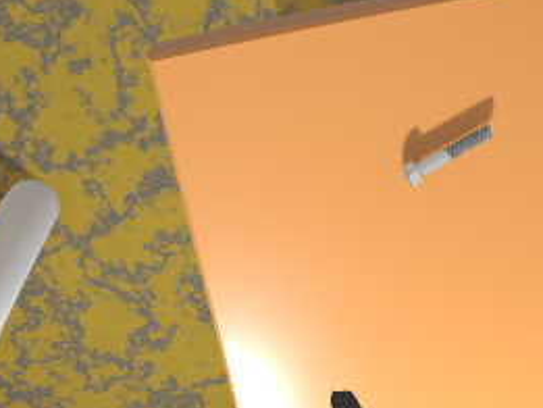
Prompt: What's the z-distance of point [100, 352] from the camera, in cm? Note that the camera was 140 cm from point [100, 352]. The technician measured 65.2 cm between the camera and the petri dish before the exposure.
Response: 140 cm

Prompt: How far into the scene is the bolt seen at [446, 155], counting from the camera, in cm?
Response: 30.2 cm

